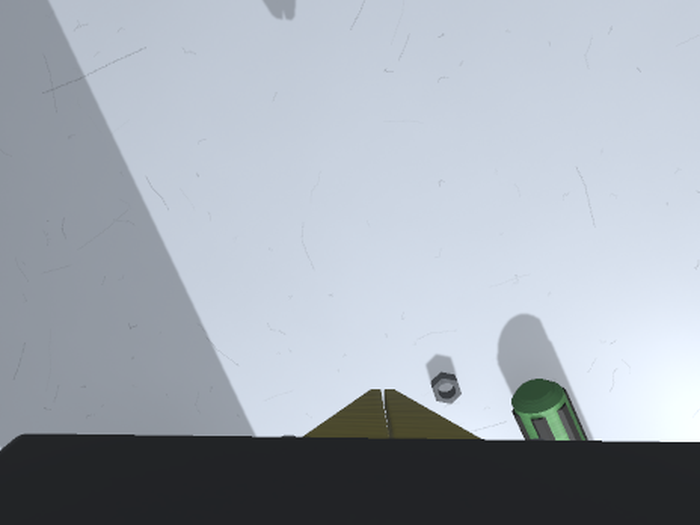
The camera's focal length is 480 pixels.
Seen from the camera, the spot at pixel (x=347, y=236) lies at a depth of 171 mm.
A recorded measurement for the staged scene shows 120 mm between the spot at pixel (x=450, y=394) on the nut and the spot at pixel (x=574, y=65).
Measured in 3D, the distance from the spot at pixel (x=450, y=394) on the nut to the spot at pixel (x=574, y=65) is 120 mm.
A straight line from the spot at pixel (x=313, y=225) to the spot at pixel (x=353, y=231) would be 15 mm long.
